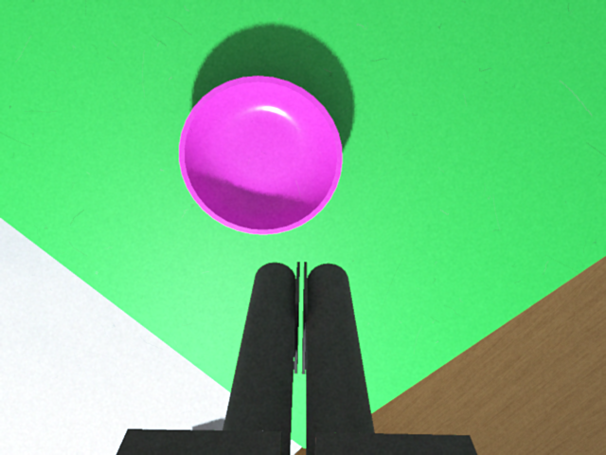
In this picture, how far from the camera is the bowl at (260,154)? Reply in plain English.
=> Approximately 11.2 inches.
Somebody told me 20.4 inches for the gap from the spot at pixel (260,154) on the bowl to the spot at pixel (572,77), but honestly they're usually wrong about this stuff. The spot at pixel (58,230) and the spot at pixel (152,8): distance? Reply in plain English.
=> It comes to 5.9 inches.
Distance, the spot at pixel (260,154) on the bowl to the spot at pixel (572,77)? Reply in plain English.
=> They're about 7.1 inches apart.
